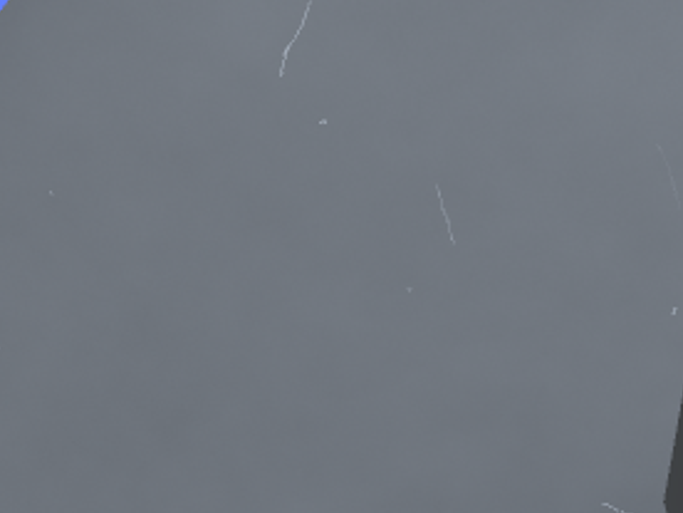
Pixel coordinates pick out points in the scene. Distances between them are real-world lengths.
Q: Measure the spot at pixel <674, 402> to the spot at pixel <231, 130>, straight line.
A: Approximately 130 mm.
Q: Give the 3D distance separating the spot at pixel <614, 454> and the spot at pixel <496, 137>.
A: Approximately 95 mm.
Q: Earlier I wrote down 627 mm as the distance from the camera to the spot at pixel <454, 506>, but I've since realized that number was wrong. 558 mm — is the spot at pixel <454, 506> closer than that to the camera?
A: Yes.
